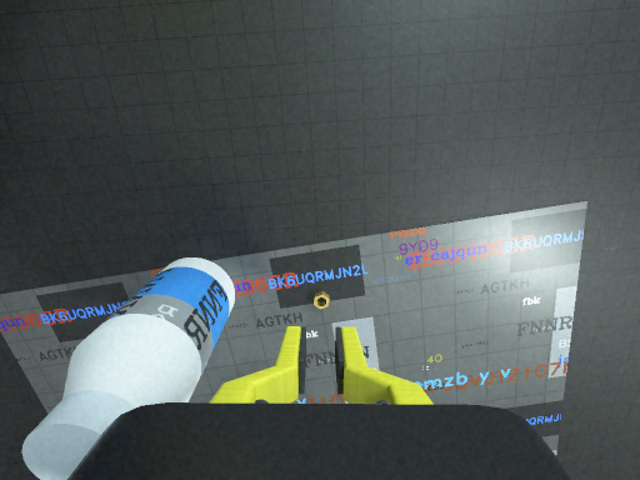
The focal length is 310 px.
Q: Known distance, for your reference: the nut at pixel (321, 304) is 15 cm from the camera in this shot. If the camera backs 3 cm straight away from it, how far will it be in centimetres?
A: 18
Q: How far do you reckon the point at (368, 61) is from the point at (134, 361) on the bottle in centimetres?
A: 12.9
